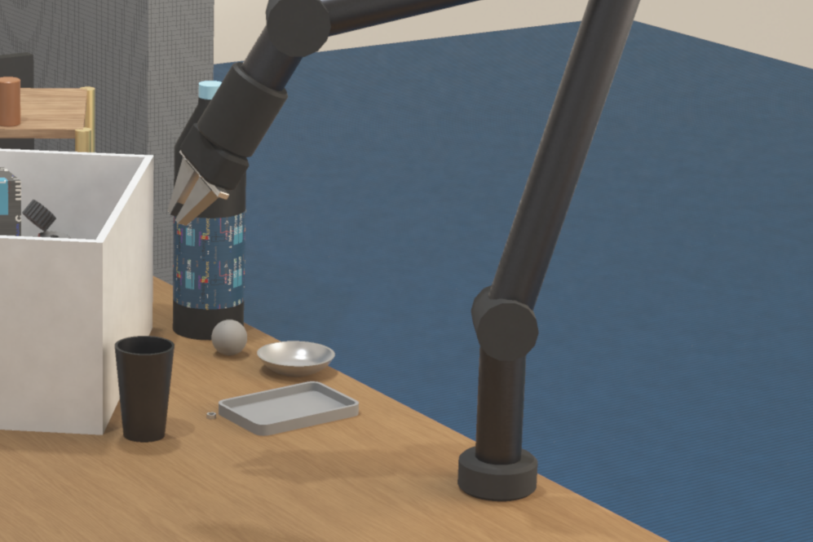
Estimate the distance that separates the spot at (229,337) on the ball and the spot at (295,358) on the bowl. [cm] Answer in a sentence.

The Euclidean distance from the spot at (229,337) on the ball to the spot at (295,358) on the bowl measures 8 cm.

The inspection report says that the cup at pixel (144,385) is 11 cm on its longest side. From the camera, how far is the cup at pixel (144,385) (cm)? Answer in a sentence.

The cup at pixel (144,385) has a depth from the camera of 261 cm.

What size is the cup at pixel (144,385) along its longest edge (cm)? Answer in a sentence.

The longest visible dimension of the cup at pixel (144,385) is 11 cm.

